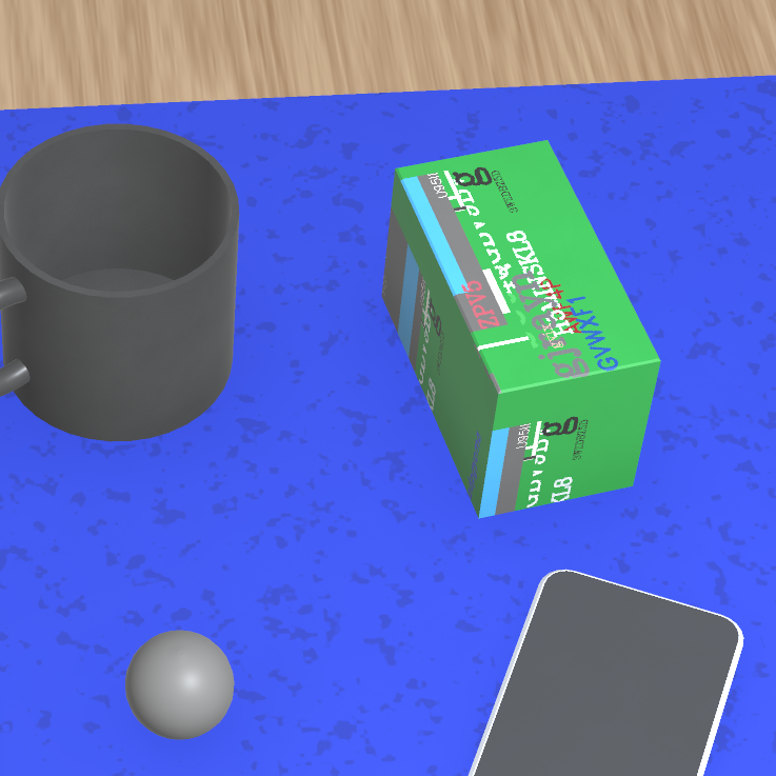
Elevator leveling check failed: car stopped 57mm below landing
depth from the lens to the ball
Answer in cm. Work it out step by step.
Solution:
Real size: about 3.7 cm
Edges: (131, 709), (228, 660)
Apparent size = sqrt((228 - 131)^2 + (709 - 660)^2) = 109 px
Focal length: about 2780 px
Depth = focal length * real size / apparent size = 2780 * 3.7 / 109 = 94.4 cm
